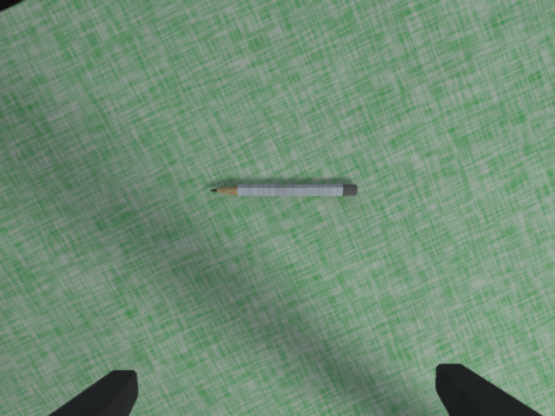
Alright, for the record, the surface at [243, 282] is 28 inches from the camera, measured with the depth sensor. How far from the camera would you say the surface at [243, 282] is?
28 inches
